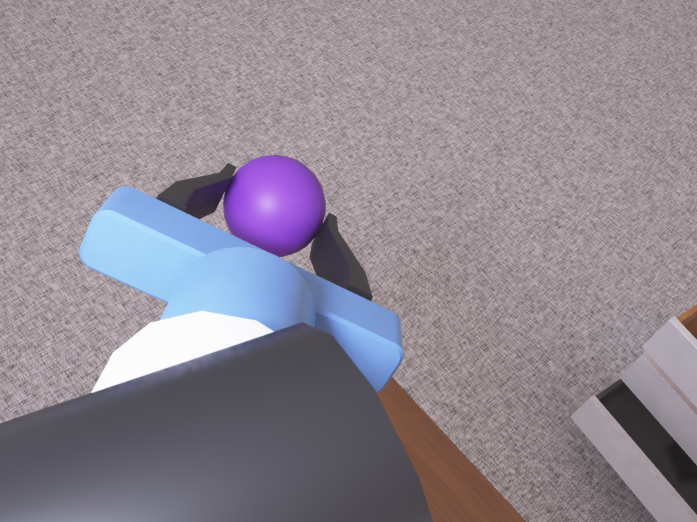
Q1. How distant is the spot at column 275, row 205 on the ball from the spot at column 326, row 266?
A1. 42 mm

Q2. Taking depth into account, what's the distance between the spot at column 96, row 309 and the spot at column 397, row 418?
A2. 993 mm

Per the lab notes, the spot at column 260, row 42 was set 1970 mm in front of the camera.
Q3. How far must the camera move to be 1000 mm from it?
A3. 970 mm

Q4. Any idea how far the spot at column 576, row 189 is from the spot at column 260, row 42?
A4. 850 mm

